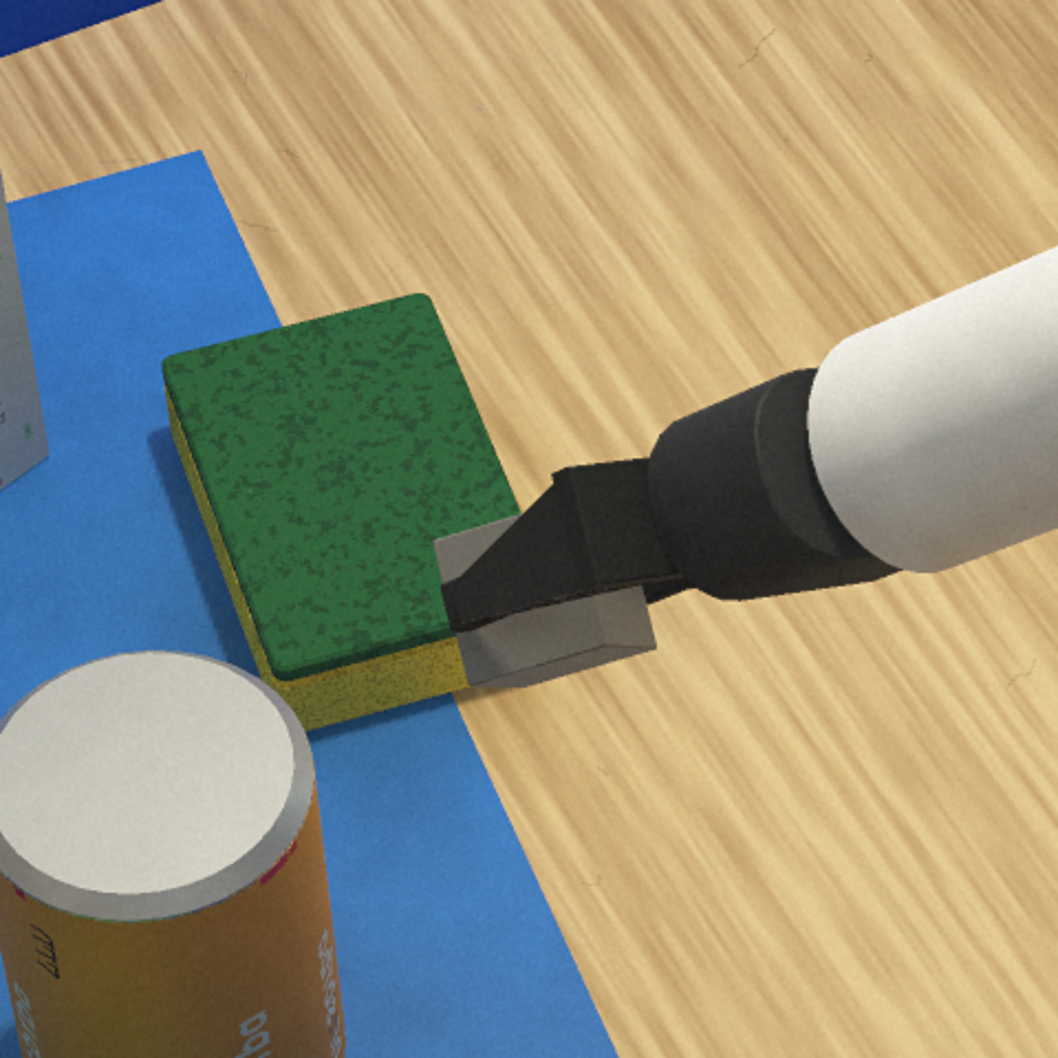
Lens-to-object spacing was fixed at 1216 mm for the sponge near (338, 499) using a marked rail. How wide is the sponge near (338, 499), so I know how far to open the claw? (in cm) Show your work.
Distance = 121.6 cm (as stated)
Endpoints: (219, 557), (496, 455)
Size in the image = √((496 - 219)² + (557 - 455)²) = 295 px
Focal length ≈ 4890 px
Real size = distance · size in the image / focal length = 121.6 · 295 / 4890 = 7.3 cm
